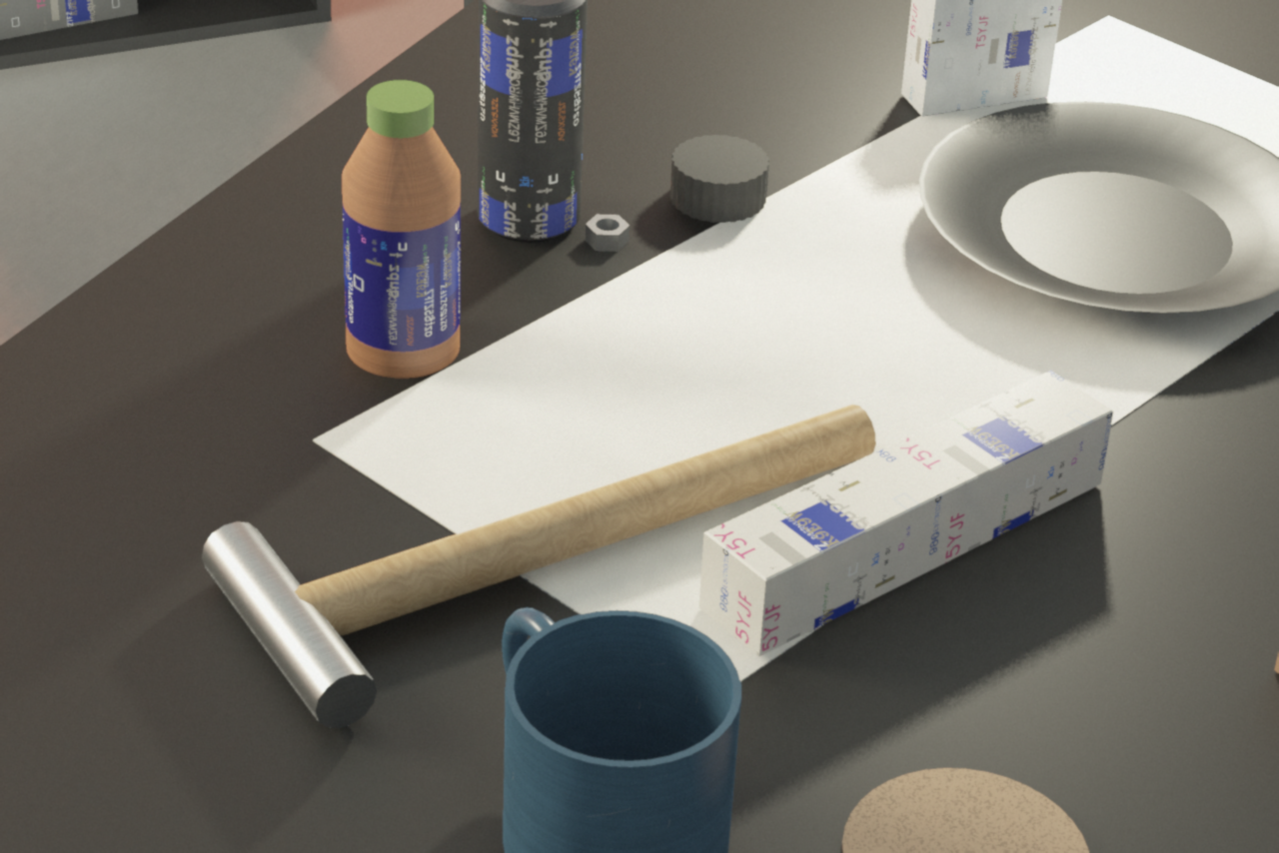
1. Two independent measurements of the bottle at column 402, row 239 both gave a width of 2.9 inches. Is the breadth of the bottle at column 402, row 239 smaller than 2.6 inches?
no
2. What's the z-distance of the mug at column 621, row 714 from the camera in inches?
around 57.1 inches
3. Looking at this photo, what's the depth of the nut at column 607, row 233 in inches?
around 74.4 inches
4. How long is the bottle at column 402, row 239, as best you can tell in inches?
around 7.7 inches
